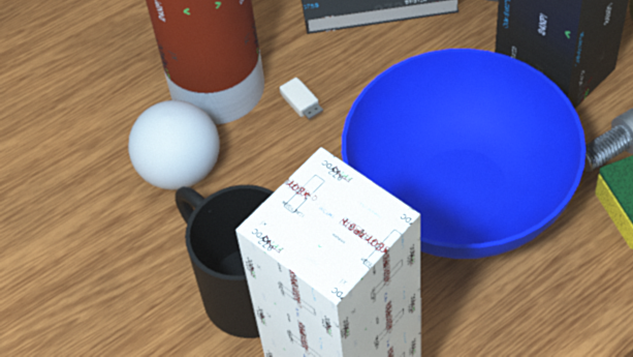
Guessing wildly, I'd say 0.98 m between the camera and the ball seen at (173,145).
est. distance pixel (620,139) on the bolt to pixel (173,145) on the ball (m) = 0.33
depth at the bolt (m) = 0.9
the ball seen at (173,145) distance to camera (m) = 0.86
